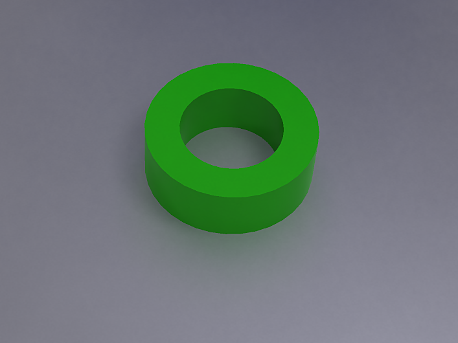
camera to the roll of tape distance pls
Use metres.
Along the camera's viewing axis, the roll of tape is 0.396 metres out.
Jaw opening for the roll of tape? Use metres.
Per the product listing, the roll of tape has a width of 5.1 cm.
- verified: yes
The width of the roll of tape is 0.051 metres.
